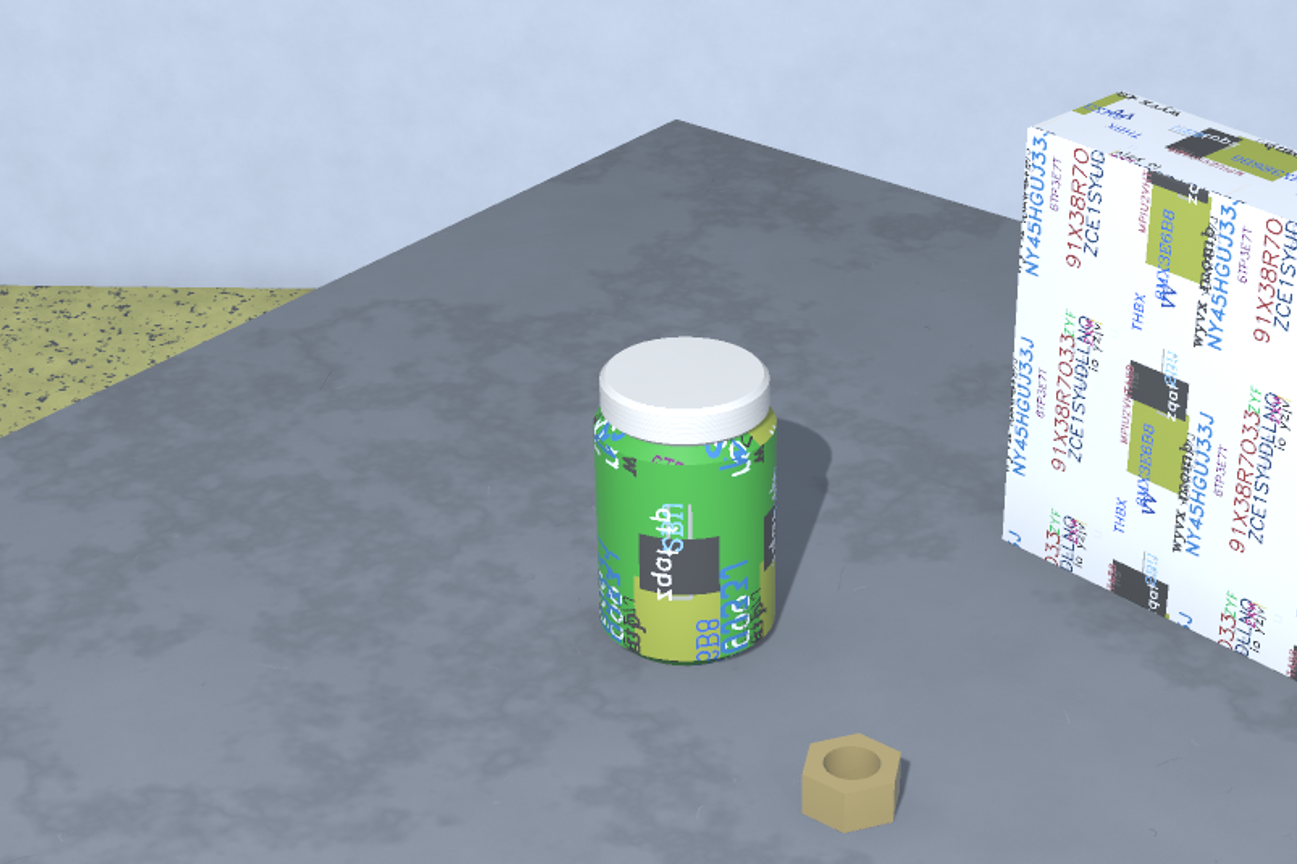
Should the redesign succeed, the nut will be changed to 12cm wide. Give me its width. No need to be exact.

about 3cm

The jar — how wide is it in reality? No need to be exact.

about 6cm

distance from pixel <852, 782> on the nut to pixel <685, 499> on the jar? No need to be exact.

about 12cm

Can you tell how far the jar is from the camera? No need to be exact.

about 96cm

